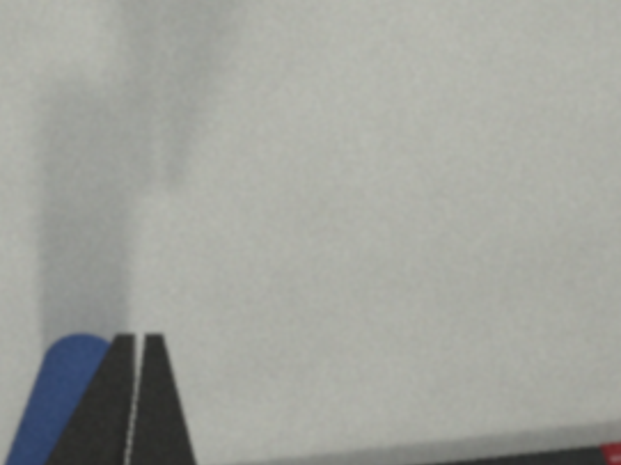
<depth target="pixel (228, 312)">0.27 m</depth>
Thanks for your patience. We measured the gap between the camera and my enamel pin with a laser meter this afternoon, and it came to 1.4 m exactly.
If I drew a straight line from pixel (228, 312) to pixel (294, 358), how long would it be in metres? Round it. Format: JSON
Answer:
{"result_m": 0.03}
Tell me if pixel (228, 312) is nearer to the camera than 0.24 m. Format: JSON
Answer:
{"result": false}
